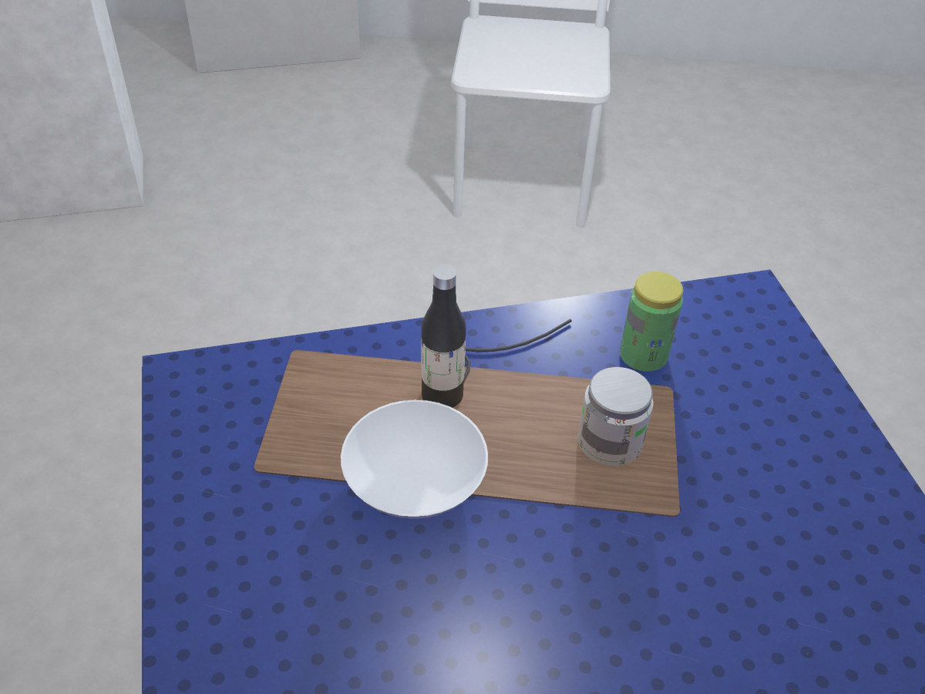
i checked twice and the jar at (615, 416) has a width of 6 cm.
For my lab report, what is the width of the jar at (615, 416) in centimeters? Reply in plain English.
6 cm wide.

